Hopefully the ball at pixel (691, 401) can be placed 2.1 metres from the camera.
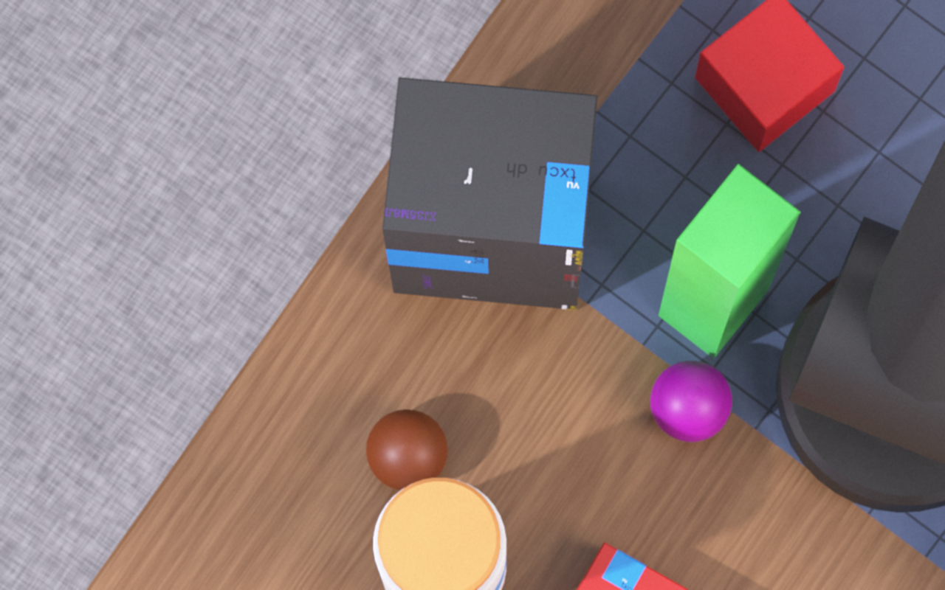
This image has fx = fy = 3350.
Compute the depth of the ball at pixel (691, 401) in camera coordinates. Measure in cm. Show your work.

Real size ≈ 3.9 cm
Opposite edges: (650, 401), (732, 401)
Apparent size = 732 − 650 = 82 px
Depth = focal length × real size ÷ apparent size = 3350 × 3.9 ÷ 82 = 159.3 cm
